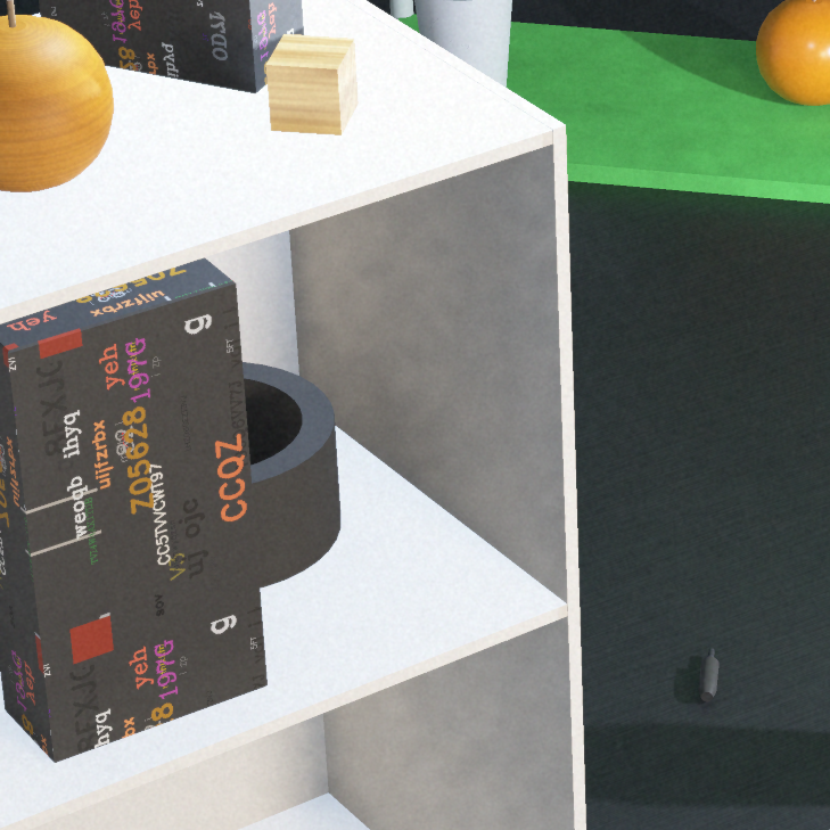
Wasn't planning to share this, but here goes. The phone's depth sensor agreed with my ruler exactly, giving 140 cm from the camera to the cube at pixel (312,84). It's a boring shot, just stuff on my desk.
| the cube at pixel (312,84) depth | 140 cm |
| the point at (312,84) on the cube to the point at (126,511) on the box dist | 16 cm |
